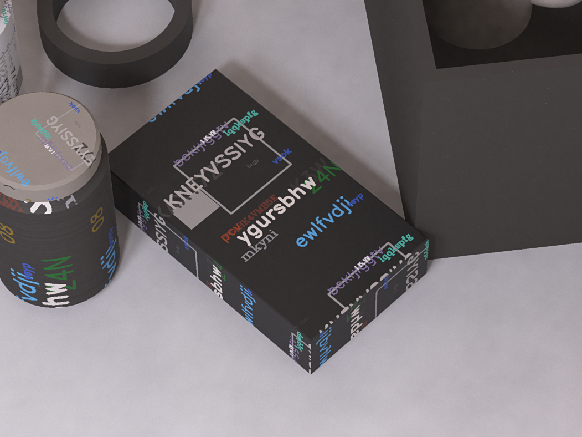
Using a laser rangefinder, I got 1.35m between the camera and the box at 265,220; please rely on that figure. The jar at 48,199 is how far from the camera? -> 1.27m
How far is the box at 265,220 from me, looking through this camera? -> 1.35m
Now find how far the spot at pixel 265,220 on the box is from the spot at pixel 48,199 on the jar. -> 0.14m
